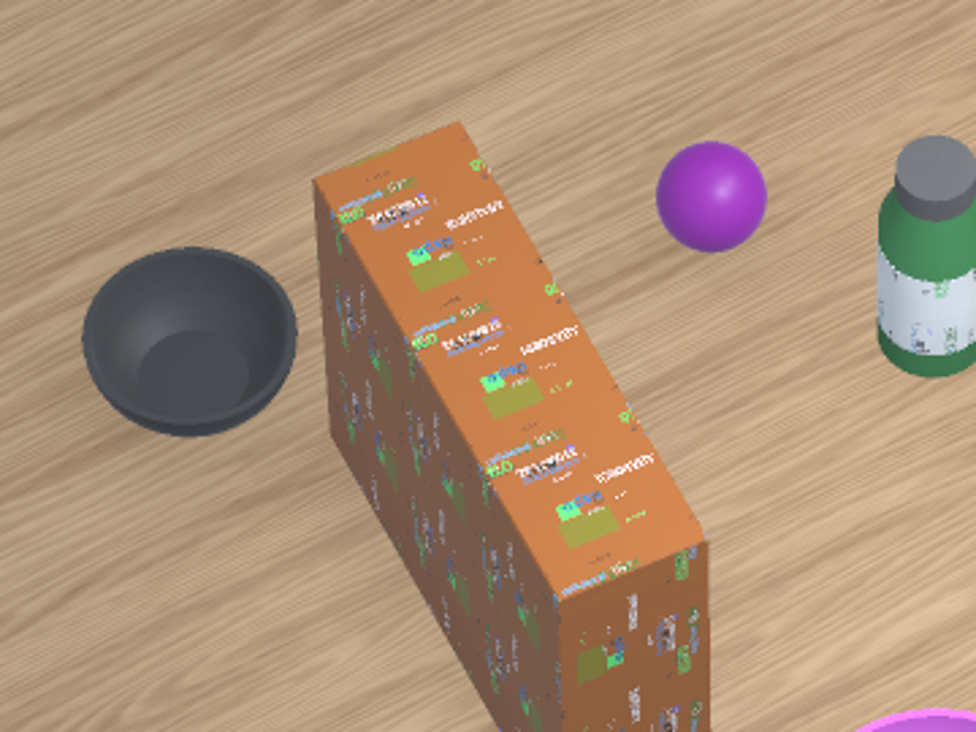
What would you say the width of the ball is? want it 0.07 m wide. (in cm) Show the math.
Distance ≈ 365.4 cm
Opposite edges: (657, 196), (765, 196)
Apparent span = 765 − 657 = 108 px
Focal length ≈ 9720 px
Physical span = distance × apparent span / focal length = 365.4 × 108 / 9720 = 4.1 cm
